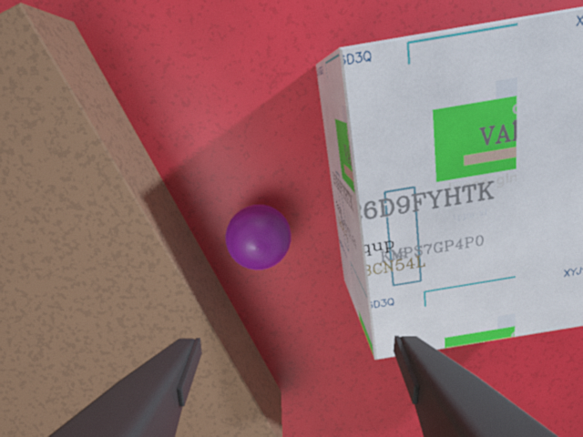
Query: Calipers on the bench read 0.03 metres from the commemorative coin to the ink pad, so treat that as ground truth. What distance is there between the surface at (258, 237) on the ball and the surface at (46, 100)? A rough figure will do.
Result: 0.11 metres
